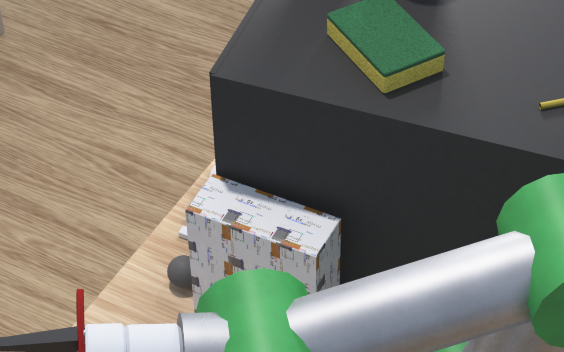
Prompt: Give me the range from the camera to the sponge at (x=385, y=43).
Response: The sponge at (x=385, y=43) has a depth from the camera of 1.409 metres.

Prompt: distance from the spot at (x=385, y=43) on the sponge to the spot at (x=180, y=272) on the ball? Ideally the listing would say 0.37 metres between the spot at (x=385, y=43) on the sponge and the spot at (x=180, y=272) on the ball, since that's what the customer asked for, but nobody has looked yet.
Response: The vector from the spot at (x=385, y=43) on the sponge to the spot at (x=180, y=272) on the ball has a length of 0.407 metres.

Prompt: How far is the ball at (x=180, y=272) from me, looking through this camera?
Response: The z-distance from the camera to the ball at (x=180, y=272) is 1.634 metres.

